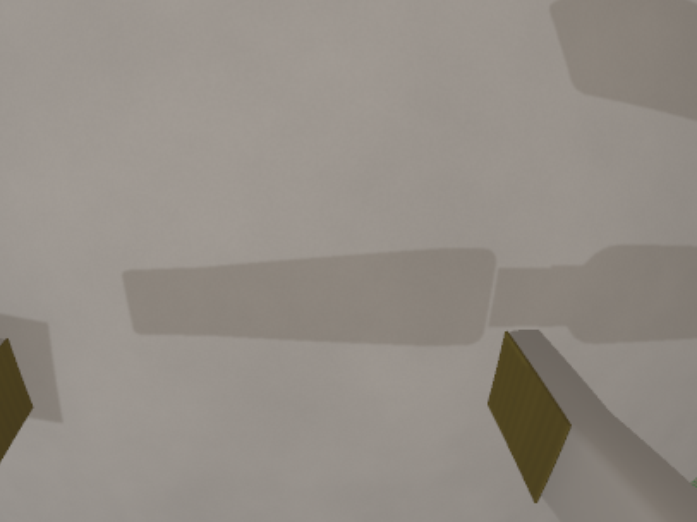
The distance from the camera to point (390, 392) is 14 cm.
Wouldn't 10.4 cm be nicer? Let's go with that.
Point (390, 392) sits 14 cm from the camera.
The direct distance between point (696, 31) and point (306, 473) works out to 18.7 cm.
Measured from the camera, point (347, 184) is 11.3 cm away.
